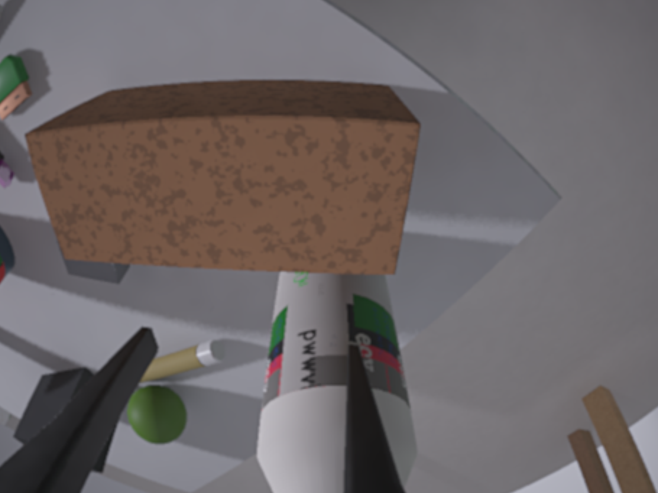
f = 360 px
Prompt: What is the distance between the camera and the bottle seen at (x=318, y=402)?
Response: 108 mm.

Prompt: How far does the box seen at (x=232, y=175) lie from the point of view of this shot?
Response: 105 mm.

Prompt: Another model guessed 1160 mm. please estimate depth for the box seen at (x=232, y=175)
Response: 105 mm.

